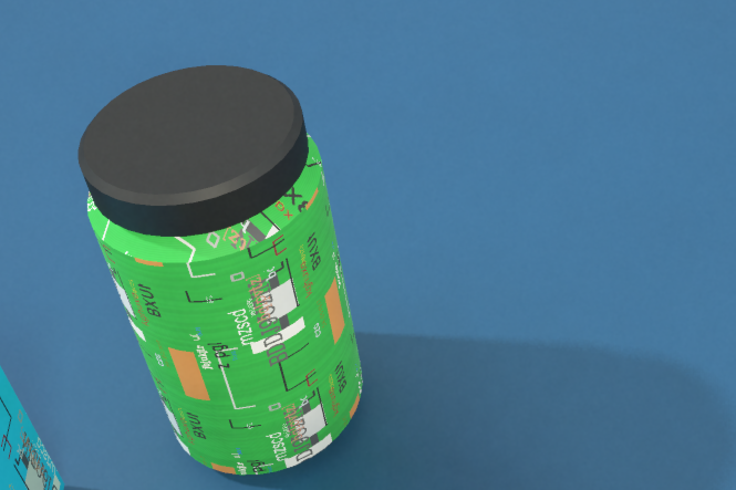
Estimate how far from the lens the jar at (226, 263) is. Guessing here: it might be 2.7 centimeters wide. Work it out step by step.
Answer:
Actual span ≈ 6.2 cm
Opposite edges: (125, 310), (333, 227)
Span in the image = √((333 − 125)² + (310 − 227)²) = 224 px
Focal length ≈ 1020 px
Depth = focal length × actual span ÷ span in the image = 1020 × 6.2 ÷ 224 = 28.2 cm
